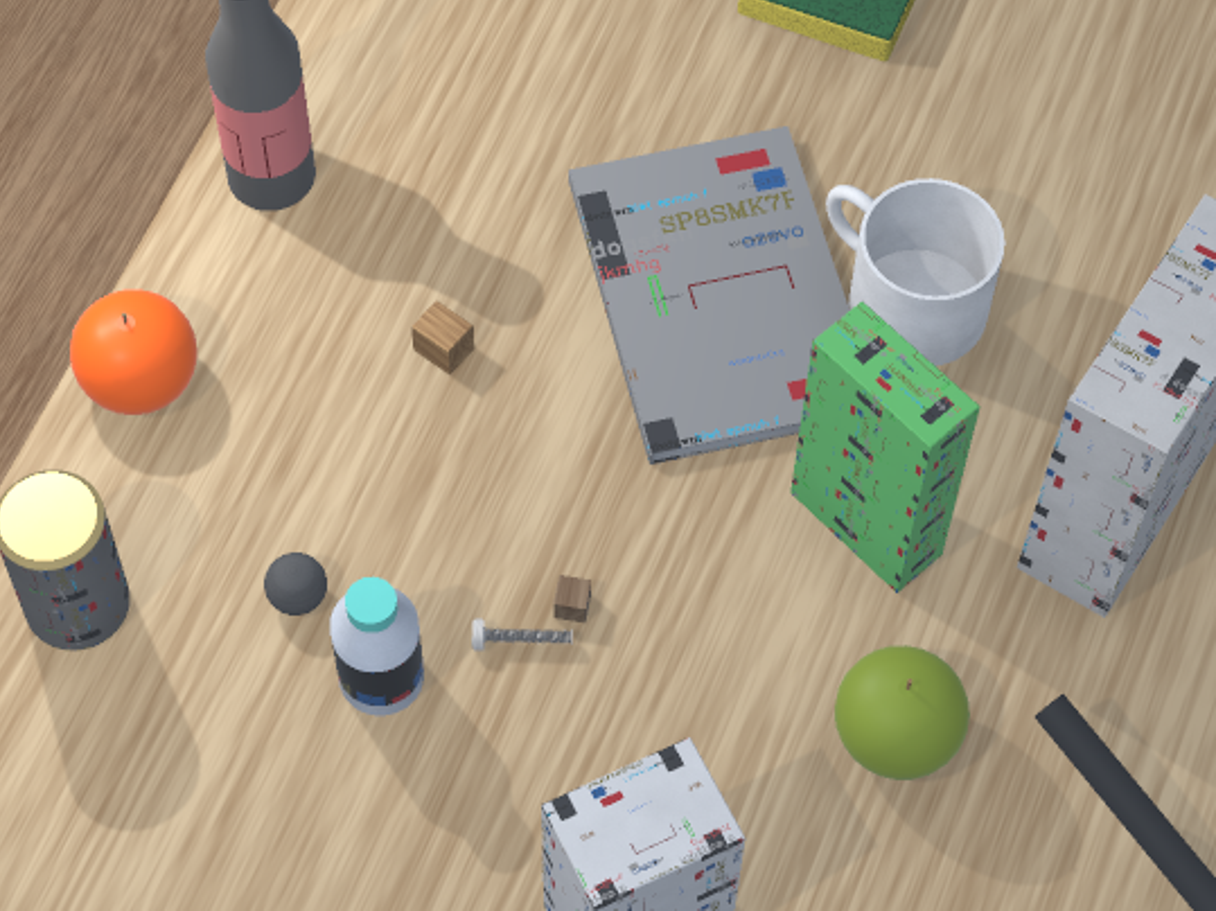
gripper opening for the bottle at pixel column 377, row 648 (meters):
0.05
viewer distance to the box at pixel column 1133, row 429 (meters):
1.6
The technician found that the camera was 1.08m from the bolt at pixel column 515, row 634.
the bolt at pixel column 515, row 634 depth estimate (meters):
1.08
